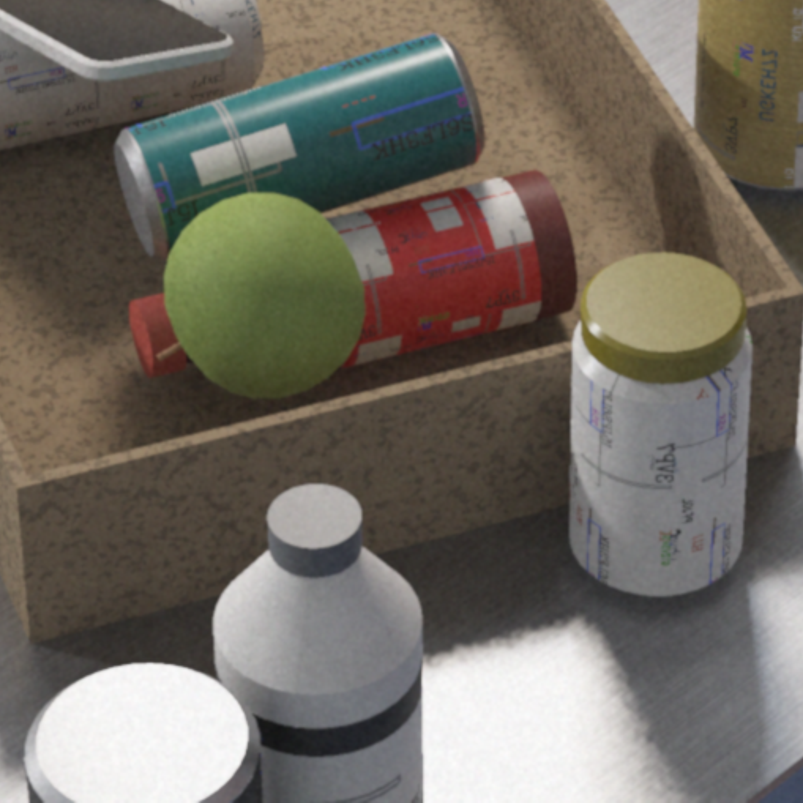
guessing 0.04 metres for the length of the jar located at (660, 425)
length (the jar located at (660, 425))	0.13 metres.
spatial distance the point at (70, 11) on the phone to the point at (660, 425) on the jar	0.34 metres.
